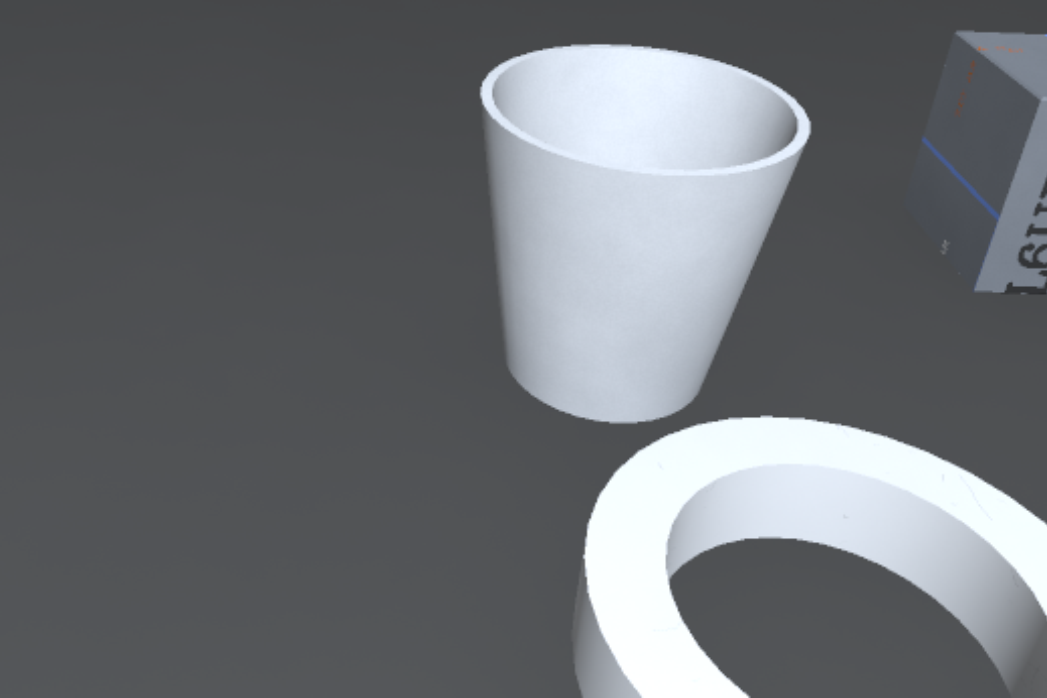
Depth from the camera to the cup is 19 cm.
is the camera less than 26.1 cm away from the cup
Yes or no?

Yes.

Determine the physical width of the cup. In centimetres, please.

5.3 cm.

